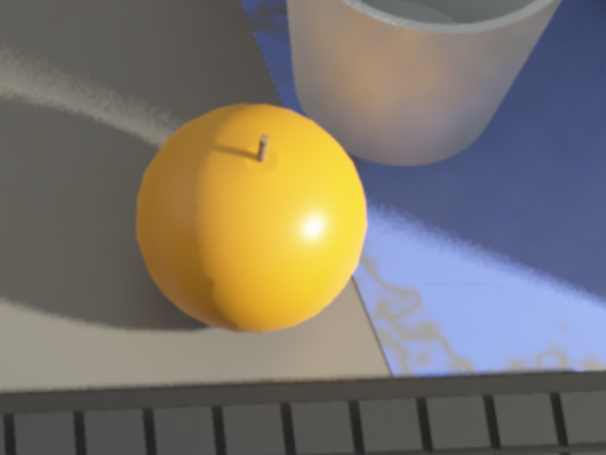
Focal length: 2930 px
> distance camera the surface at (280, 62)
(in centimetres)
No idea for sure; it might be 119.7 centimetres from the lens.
89.3 centimetres.
